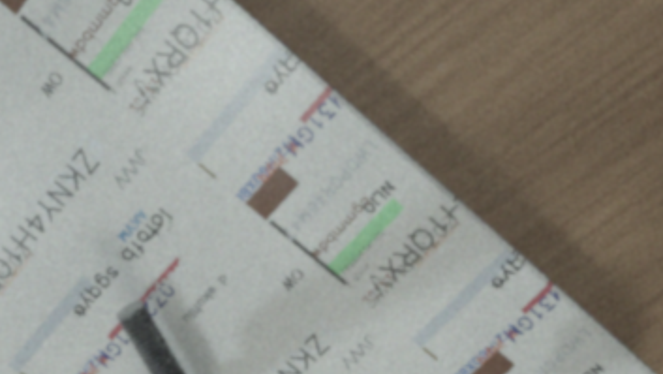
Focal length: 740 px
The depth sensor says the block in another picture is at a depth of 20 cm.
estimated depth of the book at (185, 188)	18 cm
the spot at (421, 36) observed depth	19 cm
